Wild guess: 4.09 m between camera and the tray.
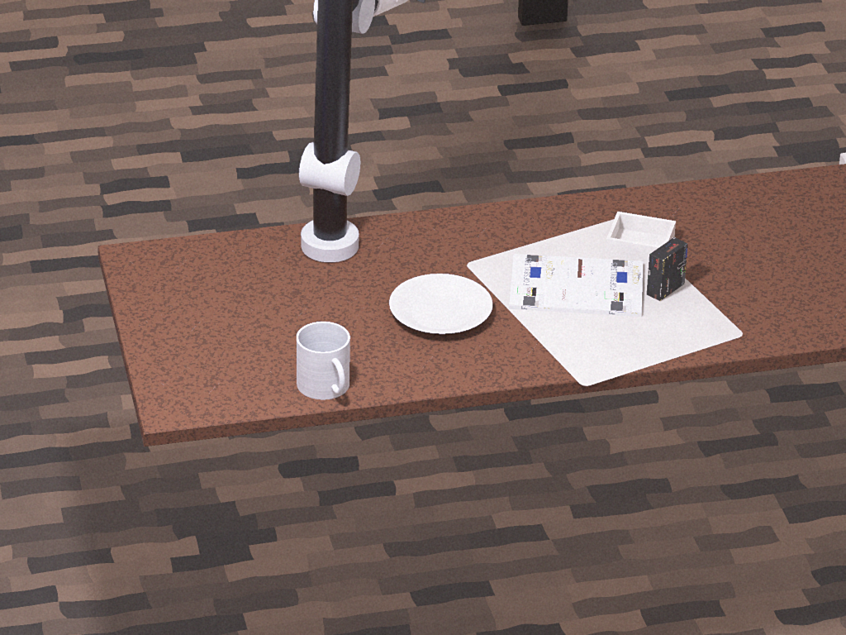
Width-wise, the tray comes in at 0.1 m.
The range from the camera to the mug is 5.11 m.
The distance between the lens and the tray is 5.57 m.
